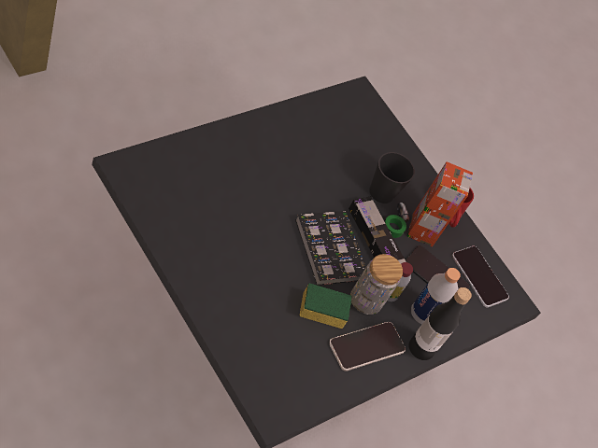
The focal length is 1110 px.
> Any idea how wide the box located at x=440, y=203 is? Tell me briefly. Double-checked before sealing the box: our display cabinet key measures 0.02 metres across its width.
Roughly 0.08 metres.
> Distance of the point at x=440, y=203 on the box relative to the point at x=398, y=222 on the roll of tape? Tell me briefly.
About 0.15 metres apart.
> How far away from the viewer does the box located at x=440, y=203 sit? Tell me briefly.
About 2.45 metres.
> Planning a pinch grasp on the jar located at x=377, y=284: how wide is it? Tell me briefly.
About 0.07 metres.
